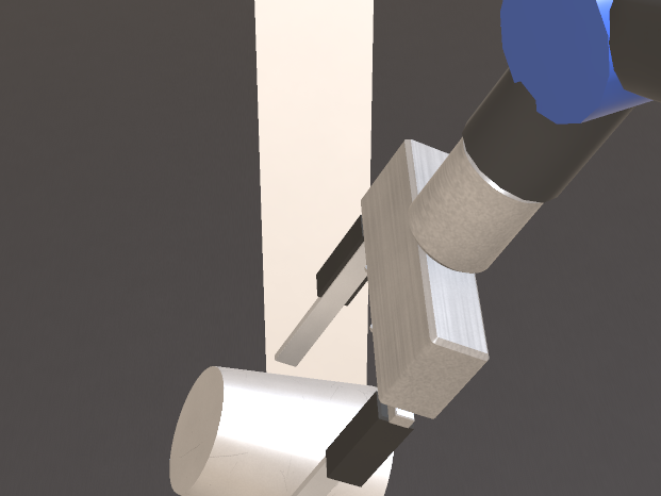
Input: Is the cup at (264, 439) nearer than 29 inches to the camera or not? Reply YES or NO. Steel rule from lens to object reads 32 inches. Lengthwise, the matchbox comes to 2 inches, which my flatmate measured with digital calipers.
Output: NO
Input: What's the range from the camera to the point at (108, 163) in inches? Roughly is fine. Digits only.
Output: 152
